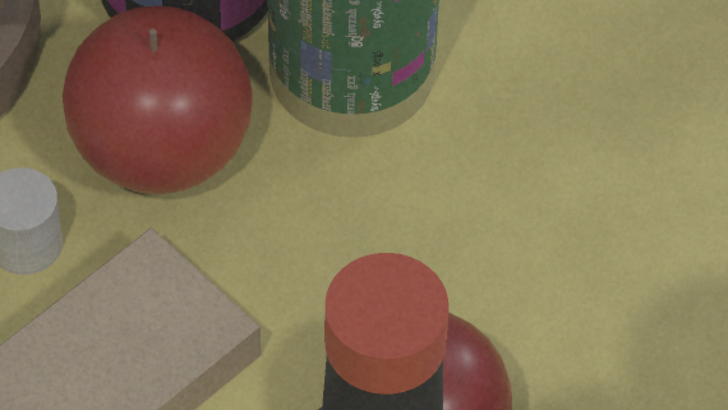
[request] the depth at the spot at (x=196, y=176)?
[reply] 1.105 m or so.
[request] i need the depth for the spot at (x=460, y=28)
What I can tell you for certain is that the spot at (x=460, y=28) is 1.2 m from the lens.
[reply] No need to estimate: it's 1.2 m.
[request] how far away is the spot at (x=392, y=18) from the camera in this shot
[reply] That's 1.114 m.
